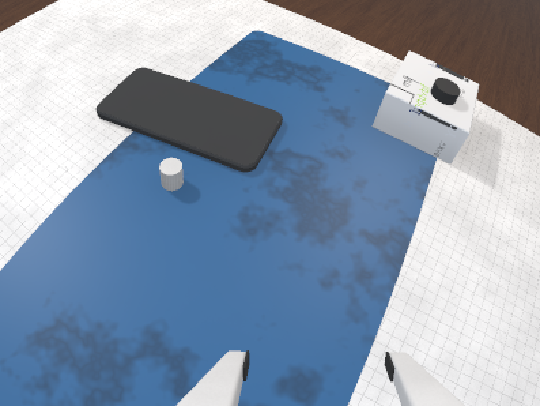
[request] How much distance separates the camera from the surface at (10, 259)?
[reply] 258 millimeters
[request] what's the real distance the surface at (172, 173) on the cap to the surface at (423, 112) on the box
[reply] 221 millimeters
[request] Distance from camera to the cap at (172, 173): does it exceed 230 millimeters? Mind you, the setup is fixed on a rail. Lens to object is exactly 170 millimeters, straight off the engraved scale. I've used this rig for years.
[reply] no
